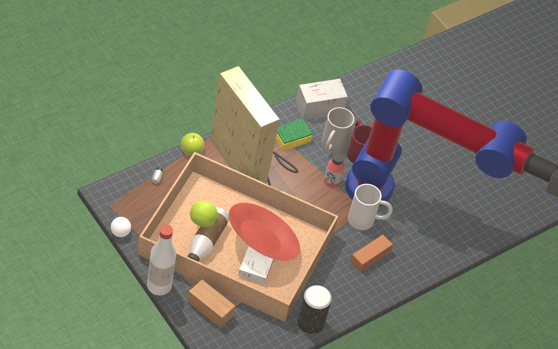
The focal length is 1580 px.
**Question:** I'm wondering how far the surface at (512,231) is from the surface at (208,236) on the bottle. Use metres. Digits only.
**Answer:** 0.8

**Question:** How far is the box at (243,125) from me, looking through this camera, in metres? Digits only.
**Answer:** 3.89

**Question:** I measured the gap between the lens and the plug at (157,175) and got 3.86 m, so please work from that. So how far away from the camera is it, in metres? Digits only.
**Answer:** 3.86

